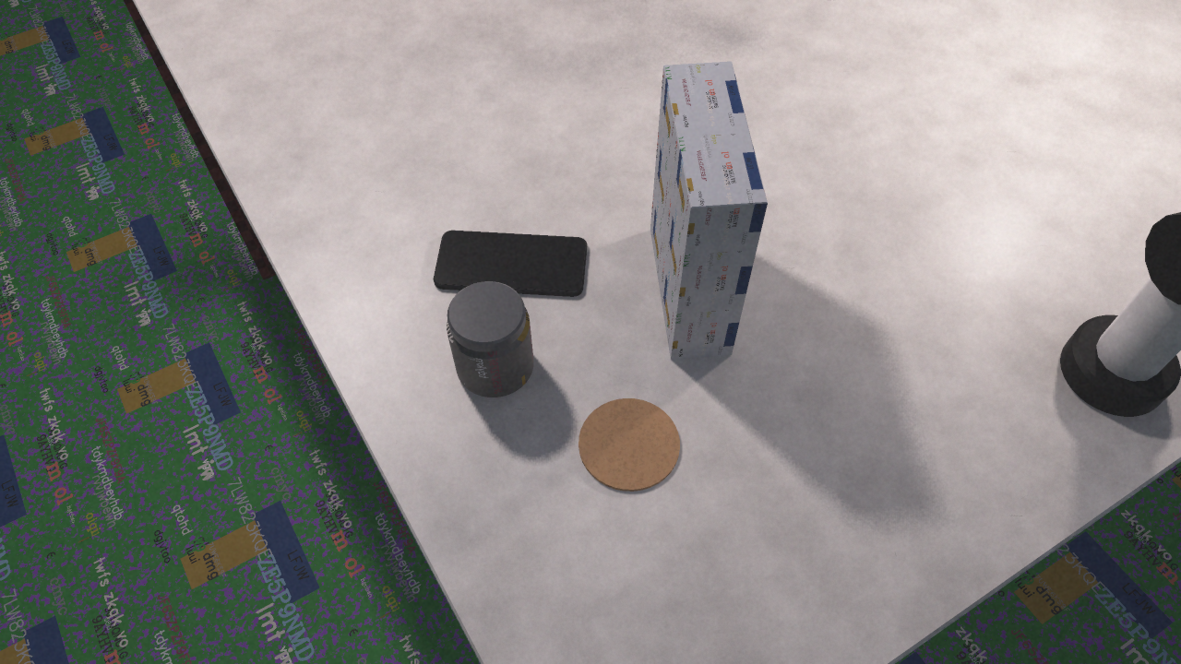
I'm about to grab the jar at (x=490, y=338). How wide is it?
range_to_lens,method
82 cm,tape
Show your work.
Depth = 82.0 cm (given)
Edge pixels: (451, 348), (529, 330)
Size in pixels = sqrt((529 - 451)**2 + (348 - 330)**2) = 80 px
Focal length ~ 920 px
Actual size = depth * size in pixels / focal length = 82.0 * 80 / 920 = 7.1 cm
